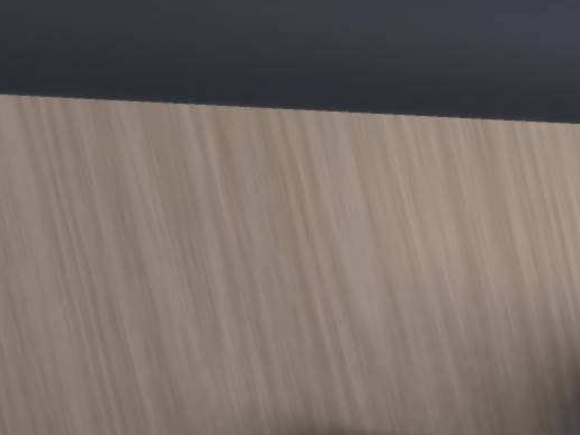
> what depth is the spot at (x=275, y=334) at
159.2 centimetres.
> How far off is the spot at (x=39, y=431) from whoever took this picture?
159.3 centimetres.
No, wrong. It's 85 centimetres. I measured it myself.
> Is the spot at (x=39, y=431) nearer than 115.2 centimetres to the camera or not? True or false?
True.
